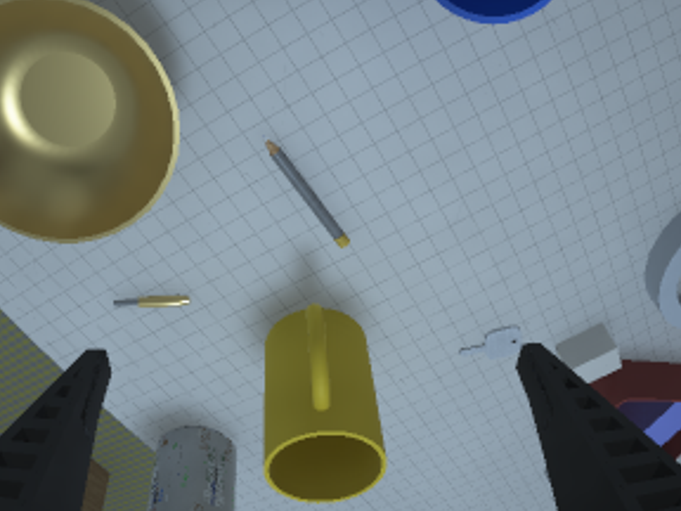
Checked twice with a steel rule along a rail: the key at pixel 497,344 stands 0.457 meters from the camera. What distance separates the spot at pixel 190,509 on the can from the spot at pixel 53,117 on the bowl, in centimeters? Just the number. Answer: 27.8
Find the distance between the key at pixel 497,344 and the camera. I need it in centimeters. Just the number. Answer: 45.7
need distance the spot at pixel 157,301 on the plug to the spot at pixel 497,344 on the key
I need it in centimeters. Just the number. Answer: 24.4
